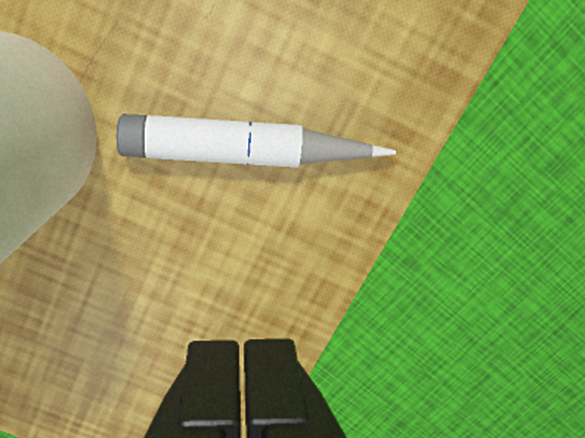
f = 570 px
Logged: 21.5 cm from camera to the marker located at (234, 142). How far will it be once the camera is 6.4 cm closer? 15.1 cm
